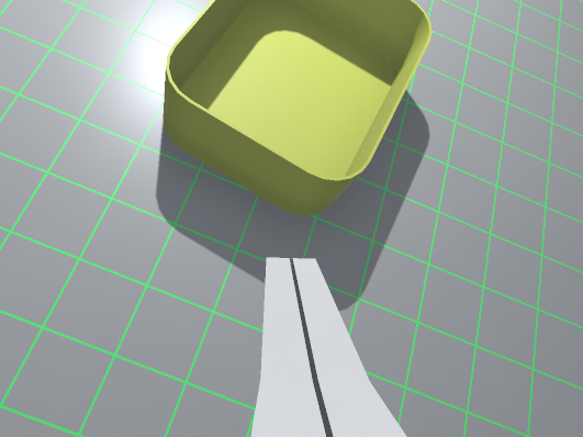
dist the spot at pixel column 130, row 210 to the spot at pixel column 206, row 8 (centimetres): 17
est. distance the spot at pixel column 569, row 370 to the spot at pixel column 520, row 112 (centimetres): 26
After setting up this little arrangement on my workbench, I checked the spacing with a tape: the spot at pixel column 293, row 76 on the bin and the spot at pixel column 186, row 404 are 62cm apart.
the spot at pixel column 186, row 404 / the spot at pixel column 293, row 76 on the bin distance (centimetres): 62
